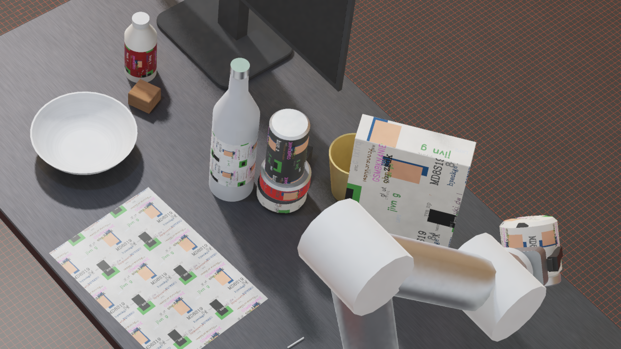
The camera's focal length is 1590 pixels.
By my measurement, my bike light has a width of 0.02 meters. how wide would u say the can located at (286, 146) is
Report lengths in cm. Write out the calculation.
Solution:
Distance ~ 255.1 cm
Endpoints: (267, 144), (307, 149)
Span in the image = sqrt((307 - 267)**2 + (149 - 144)**2) = 40 px
Actual span = distance * span in the image / focal length = 255.1 * 40 / 1590 = 6.4 cm
